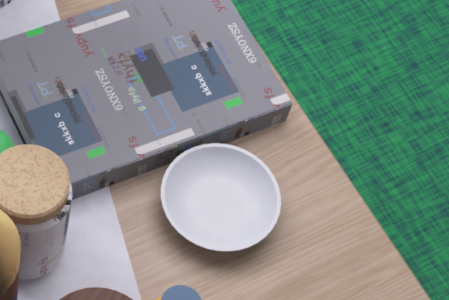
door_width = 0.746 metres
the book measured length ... 0.216 metres
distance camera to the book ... 1.162 metres
